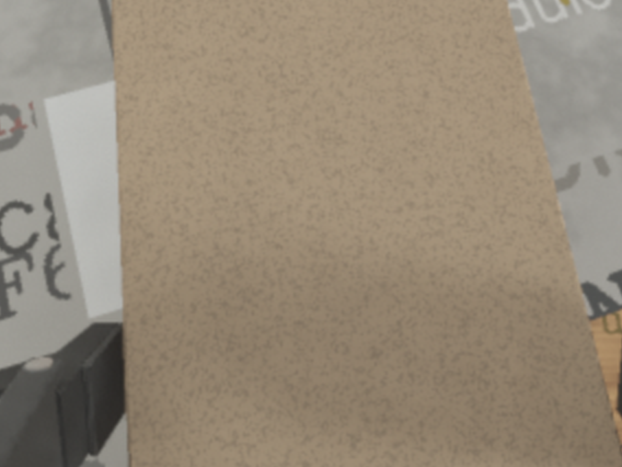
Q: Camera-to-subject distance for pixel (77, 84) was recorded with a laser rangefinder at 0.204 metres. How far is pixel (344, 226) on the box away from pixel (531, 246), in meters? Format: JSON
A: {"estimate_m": 0.039}
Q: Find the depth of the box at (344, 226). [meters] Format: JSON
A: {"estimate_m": 0.138}
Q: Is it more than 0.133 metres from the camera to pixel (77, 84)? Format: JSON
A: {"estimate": true}
